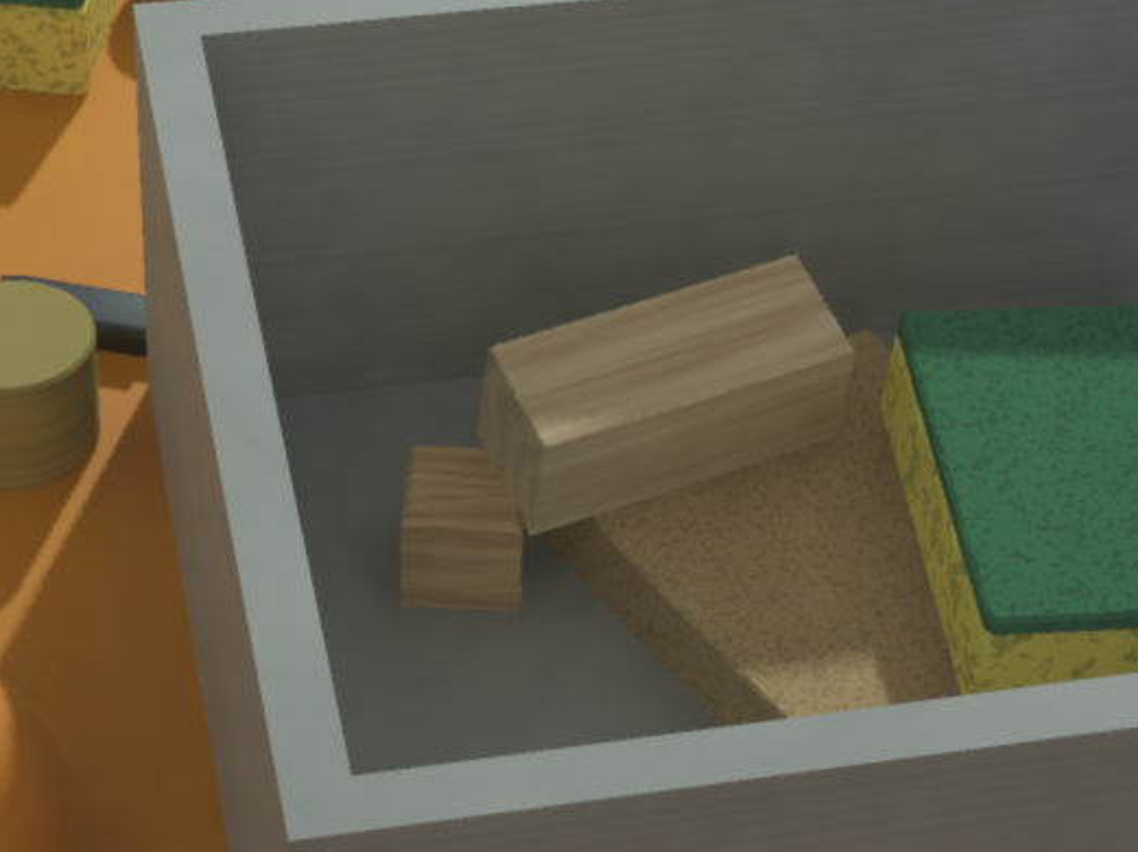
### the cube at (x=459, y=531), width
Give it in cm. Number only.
2.8

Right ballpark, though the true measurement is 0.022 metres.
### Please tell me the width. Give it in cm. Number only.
2.2

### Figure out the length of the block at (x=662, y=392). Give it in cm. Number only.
6.8

